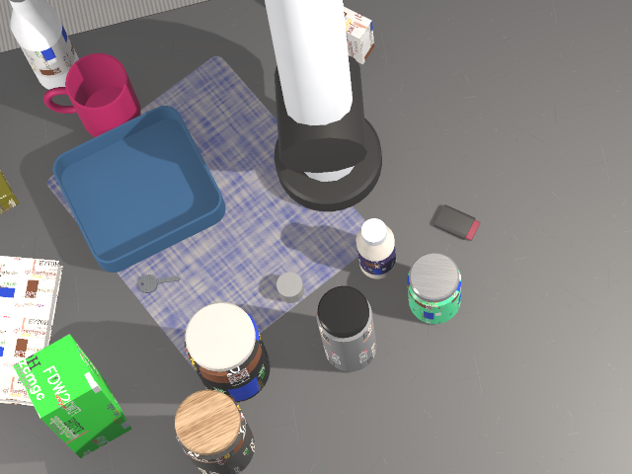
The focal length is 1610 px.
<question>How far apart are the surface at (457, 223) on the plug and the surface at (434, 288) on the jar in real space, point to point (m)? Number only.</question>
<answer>0.14</answer>
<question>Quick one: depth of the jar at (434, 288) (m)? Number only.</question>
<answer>1.88</answer>
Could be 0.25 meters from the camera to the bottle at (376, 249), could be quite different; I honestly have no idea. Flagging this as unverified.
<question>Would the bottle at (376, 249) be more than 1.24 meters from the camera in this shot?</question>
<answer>yes</answer>
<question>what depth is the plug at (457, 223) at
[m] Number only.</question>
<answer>1.99</answer>
